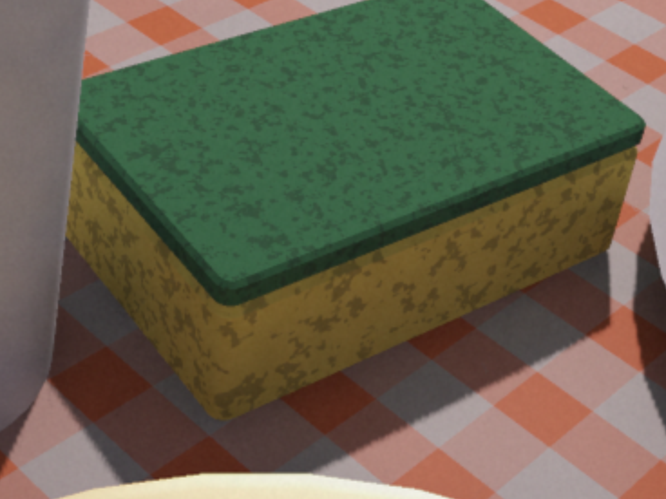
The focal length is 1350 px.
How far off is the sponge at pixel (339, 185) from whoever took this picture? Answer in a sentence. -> I'd say 25.3 centimeters.
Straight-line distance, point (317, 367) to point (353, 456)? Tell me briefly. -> Close to 1.9 centimeters.
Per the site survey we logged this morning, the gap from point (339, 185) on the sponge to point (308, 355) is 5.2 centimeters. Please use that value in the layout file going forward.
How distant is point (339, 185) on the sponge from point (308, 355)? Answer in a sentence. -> I get 5.2 centimeters.
